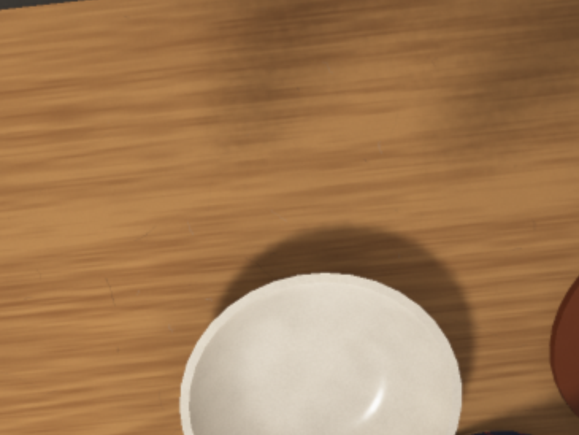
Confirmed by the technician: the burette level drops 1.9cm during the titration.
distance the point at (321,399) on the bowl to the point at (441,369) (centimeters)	4.7
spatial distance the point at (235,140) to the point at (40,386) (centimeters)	11.7
